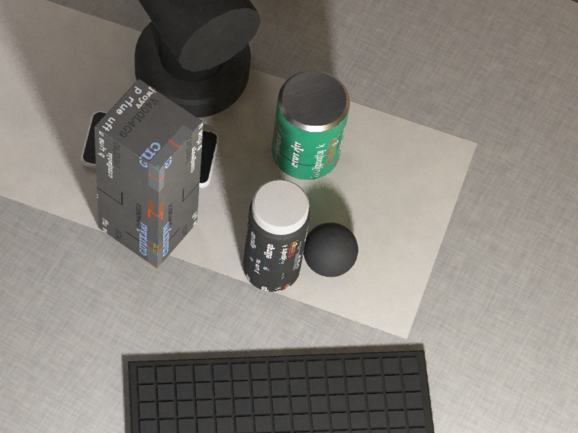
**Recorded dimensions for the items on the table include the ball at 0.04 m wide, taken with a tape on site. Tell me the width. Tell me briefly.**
The width of the ball is 0.04 m.

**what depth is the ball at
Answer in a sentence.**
Along the camera's viewing axis, the ball is 1.38 m out.

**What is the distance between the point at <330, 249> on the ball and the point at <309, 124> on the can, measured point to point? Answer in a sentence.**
The distance from the point at <330, 249> on the ball to the point at <309, 124> on the can is 0.1 m.

